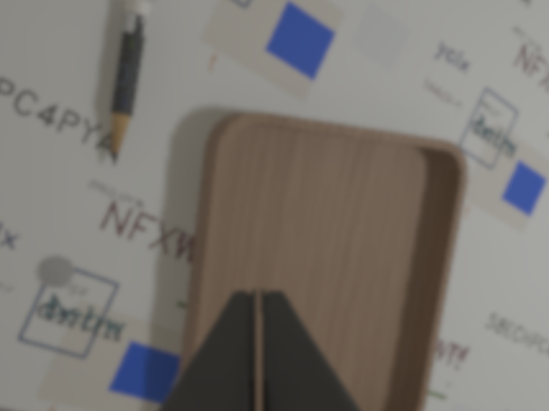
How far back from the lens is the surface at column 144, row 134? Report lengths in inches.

14.1 inches, roughly.

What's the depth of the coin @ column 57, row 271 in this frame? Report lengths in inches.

That's 13.6 inches.

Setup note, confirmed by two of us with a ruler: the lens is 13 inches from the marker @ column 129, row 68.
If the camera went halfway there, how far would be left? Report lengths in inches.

Going by the figure you gave, it's 6.5 inches.

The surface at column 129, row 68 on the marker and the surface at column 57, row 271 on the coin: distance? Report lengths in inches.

Straight line: 5.1 inches.

